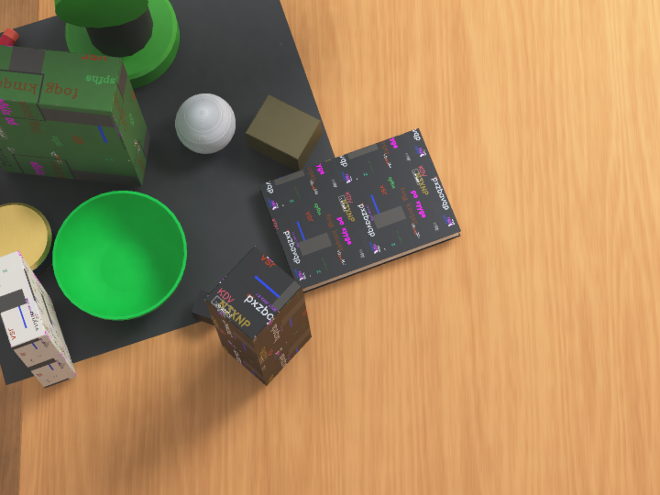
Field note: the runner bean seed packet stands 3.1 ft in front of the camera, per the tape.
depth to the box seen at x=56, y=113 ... 6 ft
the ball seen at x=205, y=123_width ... 0.2 ft
